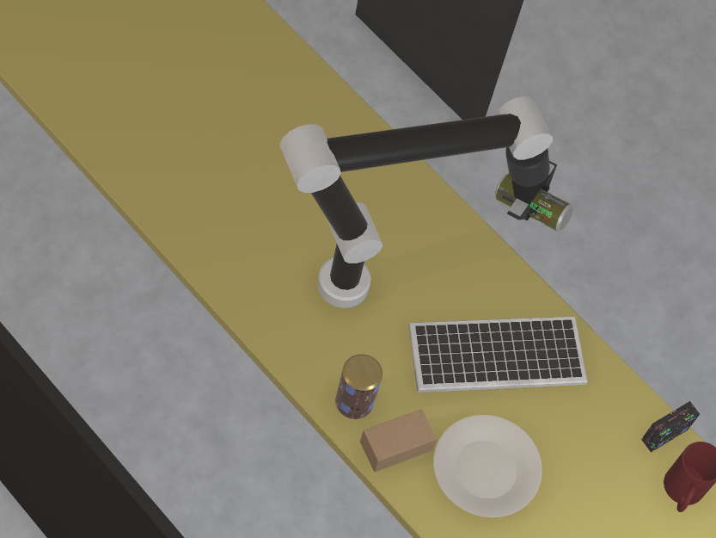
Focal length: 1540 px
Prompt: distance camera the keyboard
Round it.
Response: 2.7 metres.

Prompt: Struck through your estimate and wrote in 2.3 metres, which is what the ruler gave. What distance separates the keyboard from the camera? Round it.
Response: 2.3 metres.

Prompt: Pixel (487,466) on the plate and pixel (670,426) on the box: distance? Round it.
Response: 0.3 metres.

